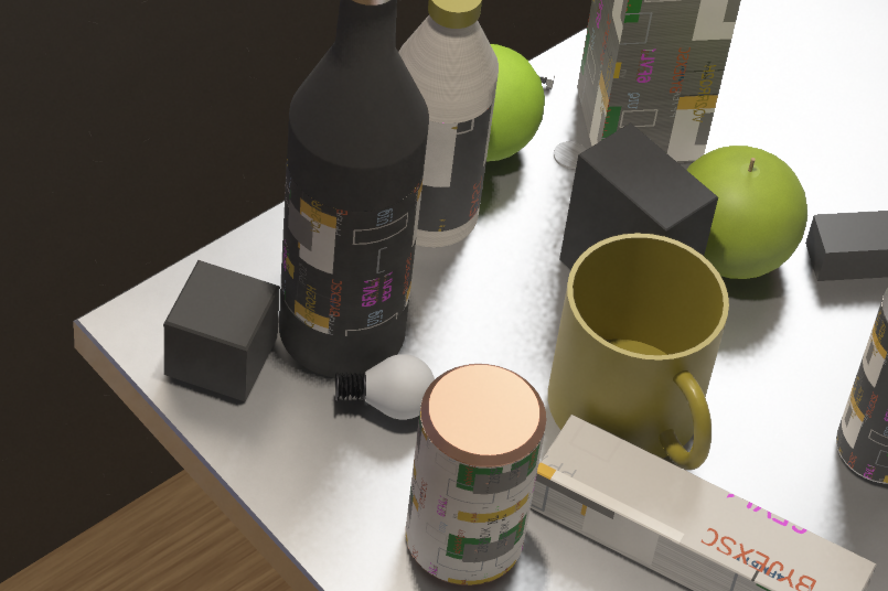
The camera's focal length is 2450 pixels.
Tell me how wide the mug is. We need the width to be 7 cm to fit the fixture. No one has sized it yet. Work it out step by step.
Distance from the camera ≈ 136.1 cm
Edges: (558, 331), (715, 360)
Apparent span = √((715 - 558)² + (360 - 331)²) = 160 px
Actual span = distance from the camera · apparent span / focal length = 136.1 · 160 / 2450 = 8.9 cm
